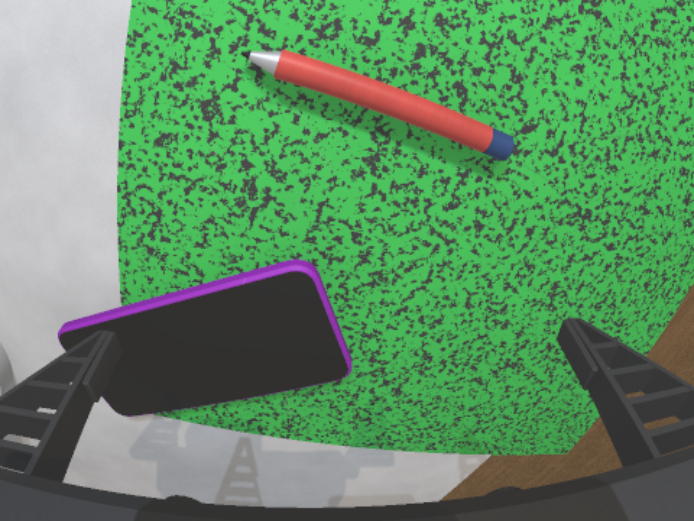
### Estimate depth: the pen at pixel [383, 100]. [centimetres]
Estimated at 14.6cm.

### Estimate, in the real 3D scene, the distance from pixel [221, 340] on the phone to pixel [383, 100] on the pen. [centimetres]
That's roughly 13.2cm.

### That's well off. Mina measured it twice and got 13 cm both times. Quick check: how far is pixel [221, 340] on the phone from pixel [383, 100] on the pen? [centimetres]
It comes to 13cm.

